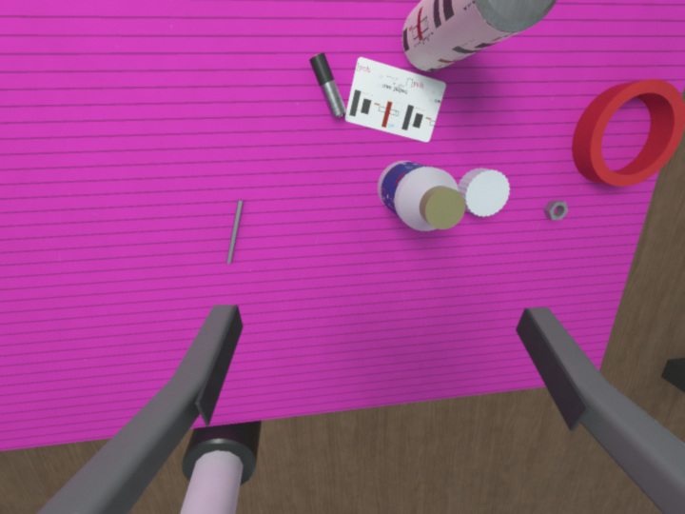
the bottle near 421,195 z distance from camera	249 mm.
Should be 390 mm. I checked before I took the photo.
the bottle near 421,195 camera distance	390 mm.
